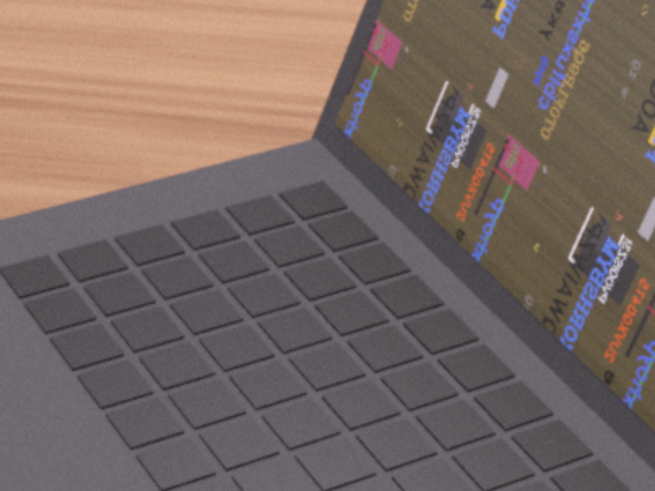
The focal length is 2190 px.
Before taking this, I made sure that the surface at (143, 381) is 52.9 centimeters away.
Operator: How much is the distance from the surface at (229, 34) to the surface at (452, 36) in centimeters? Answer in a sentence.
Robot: The vector from the surface at (229, 34) to the surface at (452, 36) has a length of 13.2 centimeters.
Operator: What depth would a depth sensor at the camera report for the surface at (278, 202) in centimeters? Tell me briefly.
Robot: The surface at (278, 202) sits 59.7 centimeters from the camera.
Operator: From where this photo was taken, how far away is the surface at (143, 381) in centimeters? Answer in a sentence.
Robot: Along the camera's viewing axis, the surface at (143, 381) is 52.9 centimeters out.
